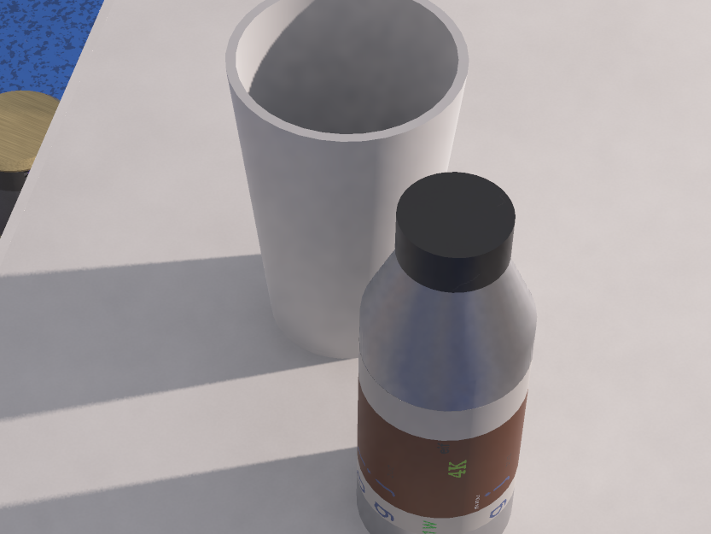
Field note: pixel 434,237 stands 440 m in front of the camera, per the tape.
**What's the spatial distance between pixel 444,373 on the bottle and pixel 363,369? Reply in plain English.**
roughly 31 millimeters

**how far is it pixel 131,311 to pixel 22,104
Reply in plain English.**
They're about 458 millimeters apart.

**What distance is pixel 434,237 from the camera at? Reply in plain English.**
Roughly 443 millimeters. The 440 m figure must have the wrong number or unit.

